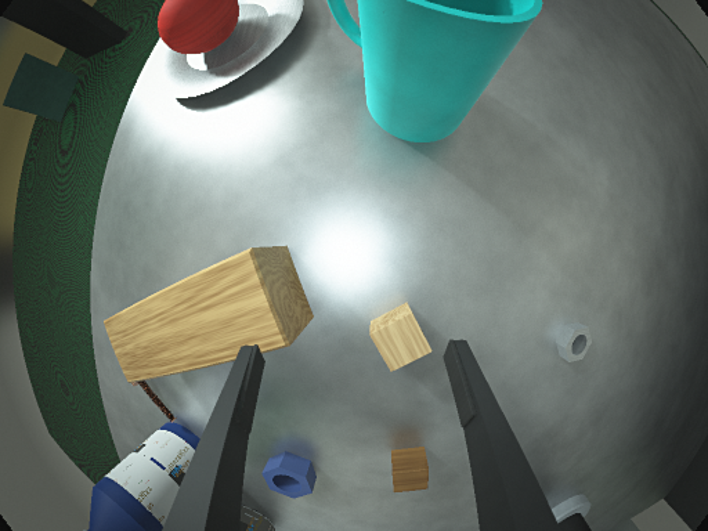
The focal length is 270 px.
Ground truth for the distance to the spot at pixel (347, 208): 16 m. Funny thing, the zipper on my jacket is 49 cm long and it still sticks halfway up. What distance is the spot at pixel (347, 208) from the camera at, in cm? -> It looks closer to 16.2 cm, so I'd double-check that 16 m.
